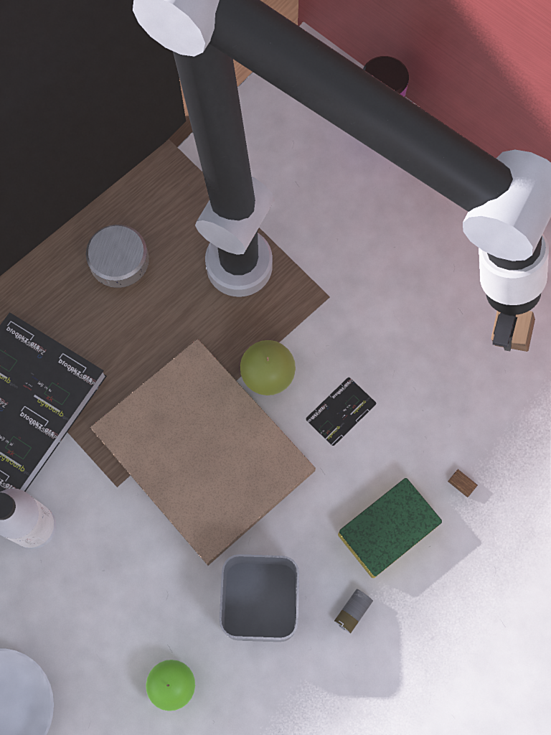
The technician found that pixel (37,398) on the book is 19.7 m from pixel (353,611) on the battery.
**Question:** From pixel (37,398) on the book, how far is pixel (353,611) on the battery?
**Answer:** Roughly 19.7 in. The 19.7 m figure must have the wrong number or unit.

